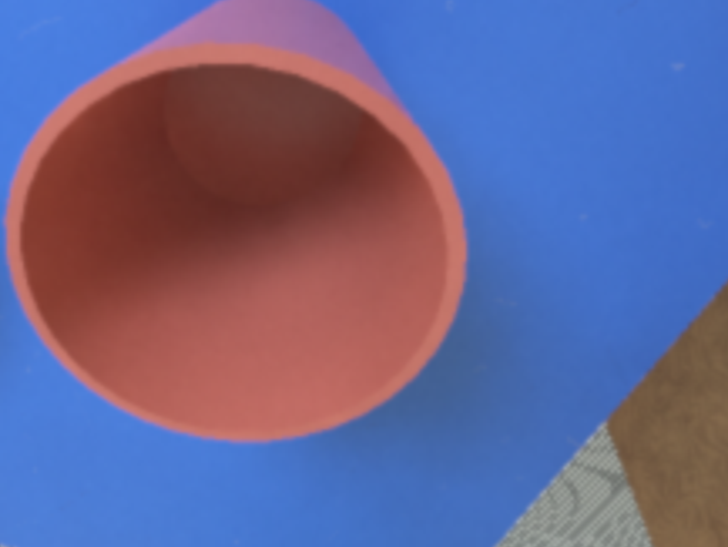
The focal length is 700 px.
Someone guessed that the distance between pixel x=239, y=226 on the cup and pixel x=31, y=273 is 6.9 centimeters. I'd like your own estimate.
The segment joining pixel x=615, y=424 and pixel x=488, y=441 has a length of 35.9 centimeters.
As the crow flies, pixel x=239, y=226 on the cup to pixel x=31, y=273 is 8.5 centimeters.
